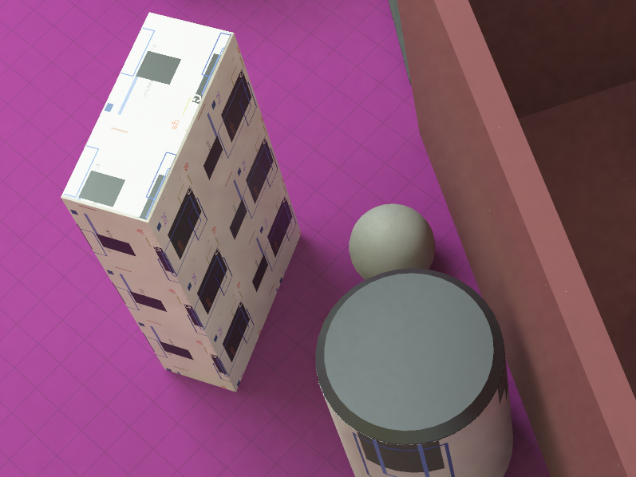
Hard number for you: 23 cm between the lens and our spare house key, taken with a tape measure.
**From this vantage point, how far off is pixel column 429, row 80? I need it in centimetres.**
67.6 centimeters.

